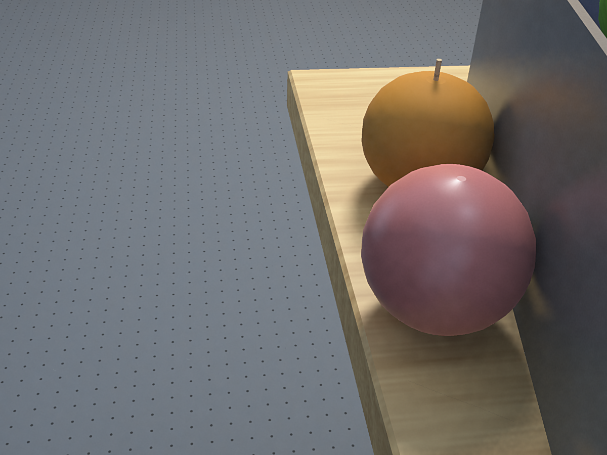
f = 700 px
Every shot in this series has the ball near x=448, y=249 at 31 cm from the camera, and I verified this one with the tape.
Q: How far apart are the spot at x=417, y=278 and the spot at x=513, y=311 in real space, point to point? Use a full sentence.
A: The segment joining the spot at x=417, y=278 and the spot at x=513, y=311 has a length of 9.2 cm.
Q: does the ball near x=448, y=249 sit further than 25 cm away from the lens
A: yes
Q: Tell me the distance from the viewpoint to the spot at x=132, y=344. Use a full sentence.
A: Along the camera's viewing axis, the spot at x=132, y=344 is 153.9 cm out.
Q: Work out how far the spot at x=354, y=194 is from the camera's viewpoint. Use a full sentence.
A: The distance from the camera to the spot at x=354, y=194 is 46.3 cm.
